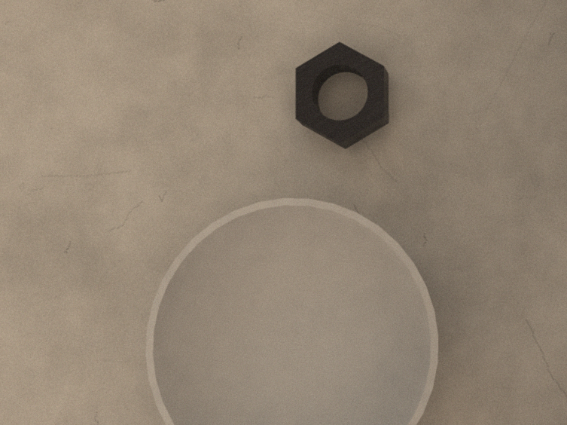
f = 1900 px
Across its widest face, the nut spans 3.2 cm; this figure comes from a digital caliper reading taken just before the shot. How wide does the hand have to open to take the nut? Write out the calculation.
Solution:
True size = 3.2 cm (from the question)
There's nothing to calculate: the width is 3.2 cm.
